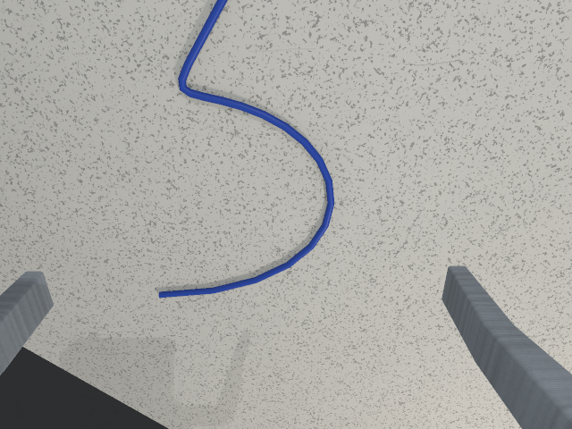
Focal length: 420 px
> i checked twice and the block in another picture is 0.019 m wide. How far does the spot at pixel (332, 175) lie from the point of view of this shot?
about 0.323 m
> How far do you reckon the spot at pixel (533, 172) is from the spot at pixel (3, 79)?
about 0.389 m
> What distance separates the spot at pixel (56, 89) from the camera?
about 0.3 m
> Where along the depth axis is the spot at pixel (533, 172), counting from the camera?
about 0.315 m
